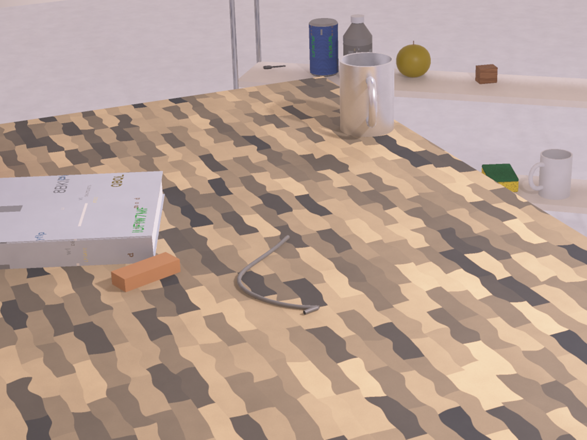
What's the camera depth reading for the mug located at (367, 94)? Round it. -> 138 cm.
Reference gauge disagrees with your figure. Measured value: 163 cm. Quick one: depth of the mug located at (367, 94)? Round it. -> 163 cm.
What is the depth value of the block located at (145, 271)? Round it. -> 124 cm.
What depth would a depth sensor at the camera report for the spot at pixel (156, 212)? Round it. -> 137 cm.
